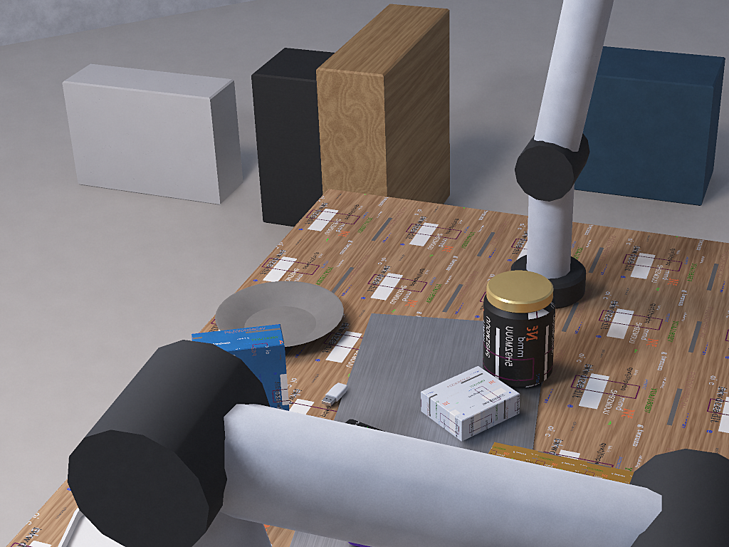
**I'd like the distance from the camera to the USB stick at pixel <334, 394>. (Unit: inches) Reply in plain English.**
The USB stick at pixel <334, 394> sits 58.3 in from the camera.

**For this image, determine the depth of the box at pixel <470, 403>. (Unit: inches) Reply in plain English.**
The distance between the lens and the box at pixel <470, 403> is 56 in.

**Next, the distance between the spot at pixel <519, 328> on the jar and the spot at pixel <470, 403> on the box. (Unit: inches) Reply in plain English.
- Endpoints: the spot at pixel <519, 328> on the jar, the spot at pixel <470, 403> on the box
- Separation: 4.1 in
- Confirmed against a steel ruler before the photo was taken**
The spot at pixel <519, 328> on the jar and the spot at pixel <470, 403> on the box are 4.1 in apart.

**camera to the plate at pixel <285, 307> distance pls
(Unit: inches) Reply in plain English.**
The plate at pixel <285, 307> sits 67.3 in from the camera.

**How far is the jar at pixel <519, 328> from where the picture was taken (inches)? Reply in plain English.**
The camera sees the jar at pixel <519, 328> at a depth of 58.5 in.

